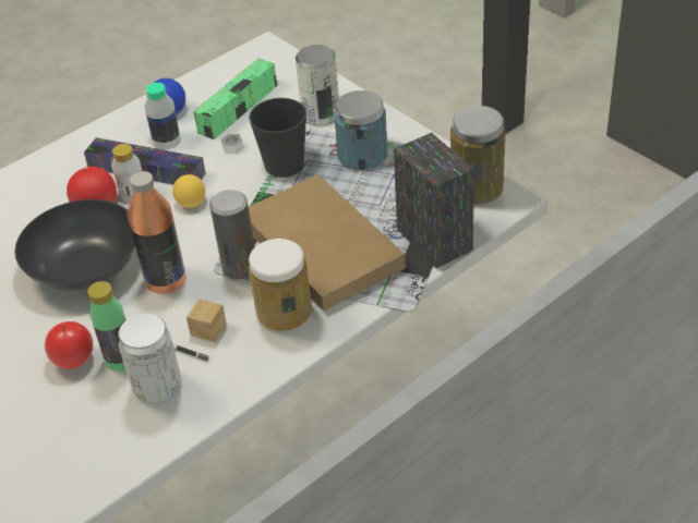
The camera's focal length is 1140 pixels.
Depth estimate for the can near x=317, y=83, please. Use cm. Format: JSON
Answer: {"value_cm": 185.7}
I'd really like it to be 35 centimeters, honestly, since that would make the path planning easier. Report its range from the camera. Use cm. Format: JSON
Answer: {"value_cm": 185.7}
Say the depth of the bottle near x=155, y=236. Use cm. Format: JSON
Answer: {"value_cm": 157.9}
